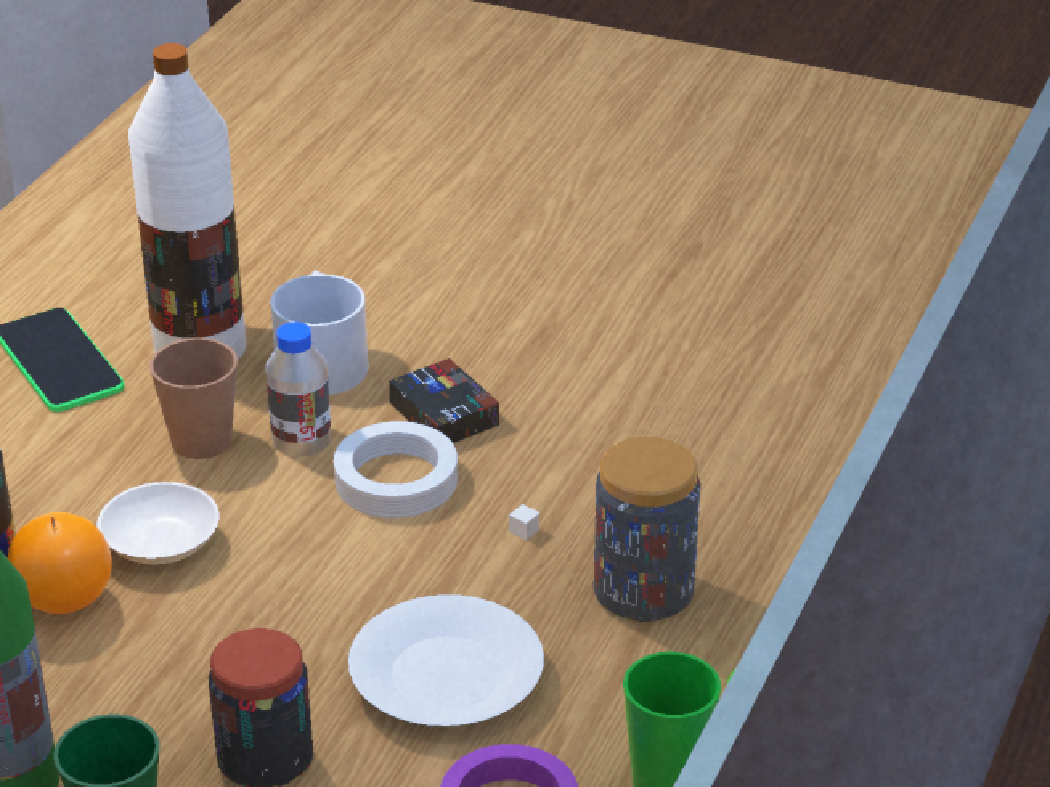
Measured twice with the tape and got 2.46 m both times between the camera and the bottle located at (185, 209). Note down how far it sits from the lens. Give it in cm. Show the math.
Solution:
Depth = 246.0 cm (your figure)
So the depth is 246.0 cm.
